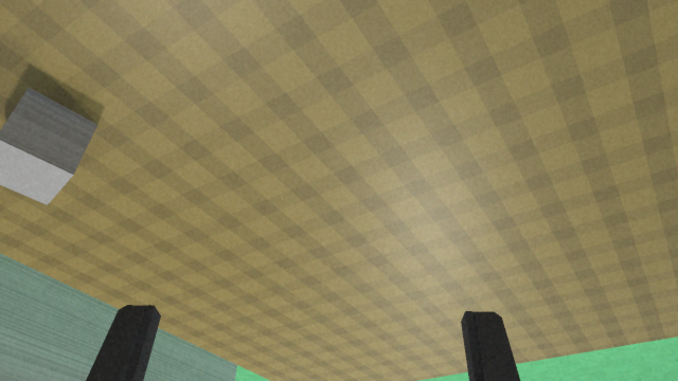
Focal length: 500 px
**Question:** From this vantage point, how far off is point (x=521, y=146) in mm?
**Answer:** About 265mm.

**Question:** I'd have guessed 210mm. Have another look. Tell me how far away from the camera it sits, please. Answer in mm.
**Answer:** About 265mm.

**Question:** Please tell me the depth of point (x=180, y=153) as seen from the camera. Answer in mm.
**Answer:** About 278mm.

